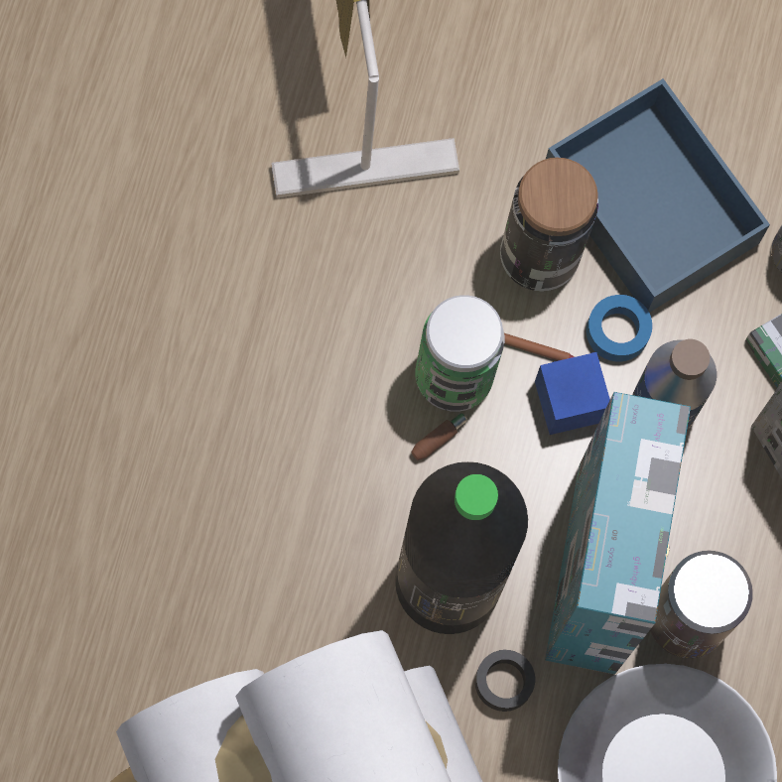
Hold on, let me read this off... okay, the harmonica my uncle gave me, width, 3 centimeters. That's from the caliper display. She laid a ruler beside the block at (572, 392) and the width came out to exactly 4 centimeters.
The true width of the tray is 9 centimeters.
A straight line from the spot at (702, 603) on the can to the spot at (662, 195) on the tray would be 29 centimeters long.
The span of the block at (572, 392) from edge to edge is 4 centimeters.
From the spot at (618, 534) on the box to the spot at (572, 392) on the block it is 17 centimeters.
